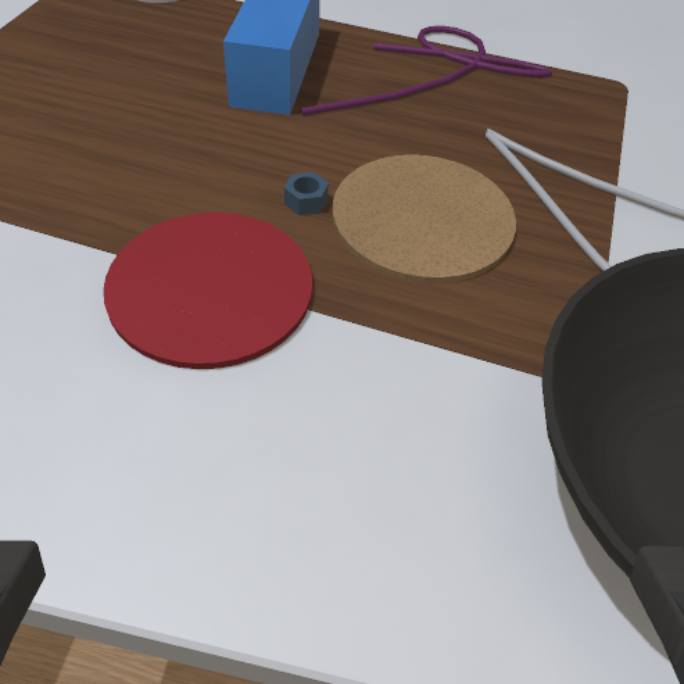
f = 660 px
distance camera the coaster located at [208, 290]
28.5 cm.
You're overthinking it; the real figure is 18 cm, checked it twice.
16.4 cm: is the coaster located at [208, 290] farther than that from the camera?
Yes.
